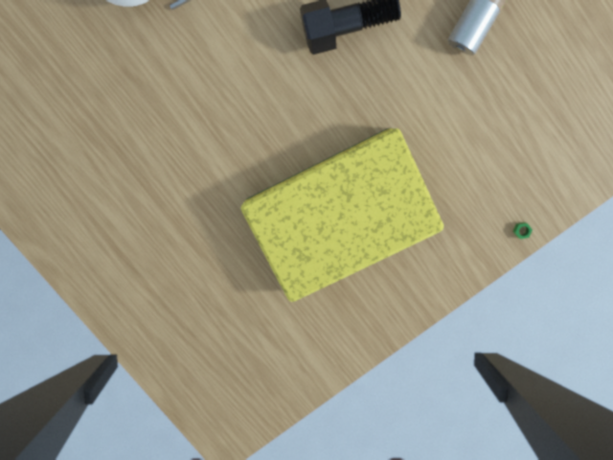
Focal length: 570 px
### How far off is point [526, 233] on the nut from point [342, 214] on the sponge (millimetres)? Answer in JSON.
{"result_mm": 123}

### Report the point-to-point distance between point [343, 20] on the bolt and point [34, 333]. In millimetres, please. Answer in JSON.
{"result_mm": 1030}

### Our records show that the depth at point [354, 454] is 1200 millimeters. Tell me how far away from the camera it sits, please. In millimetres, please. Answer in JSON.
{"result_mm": 1200}

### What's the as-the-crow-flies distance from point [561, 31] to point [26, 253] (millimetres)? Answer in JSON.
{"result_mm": 370}

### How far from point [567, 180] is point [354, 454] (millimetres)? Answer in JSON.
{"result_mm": 977}

